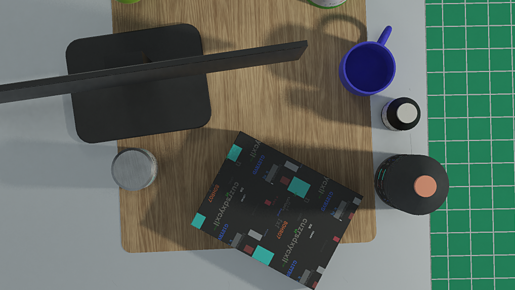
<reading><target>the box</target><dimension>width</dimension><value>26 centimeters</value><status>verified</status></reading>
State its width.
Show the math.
Physical span: about 26.0 cm (from the question)
There's nothing to calculate: the width is 26.0 cm.
